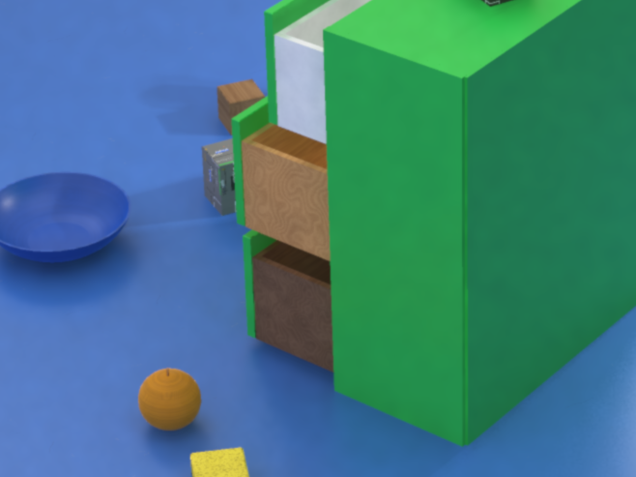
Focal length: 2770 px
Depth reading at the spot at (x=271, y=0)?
4.15 m
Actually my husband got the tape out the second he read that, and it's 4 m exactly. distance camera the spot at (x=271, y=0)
4 m
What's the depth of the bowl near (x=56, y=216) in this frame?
3.51 m
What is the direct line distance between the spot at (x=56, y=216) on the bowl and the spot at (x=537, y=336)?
0.7 m
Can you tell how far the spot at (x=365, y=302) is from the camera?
3.08 m
